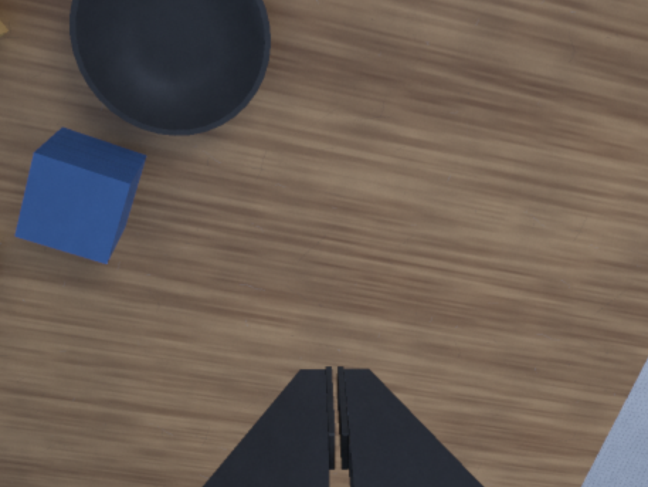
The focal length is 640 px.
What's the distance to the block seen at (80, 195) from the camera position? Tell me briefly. 12.6 inches, roughly.
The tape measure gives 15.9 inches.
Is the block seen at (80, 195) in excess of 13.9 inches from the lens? yes
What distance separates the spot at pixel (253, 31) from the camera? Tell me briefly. The camera is 16.1 inches from the spot at pixel (253, 31).
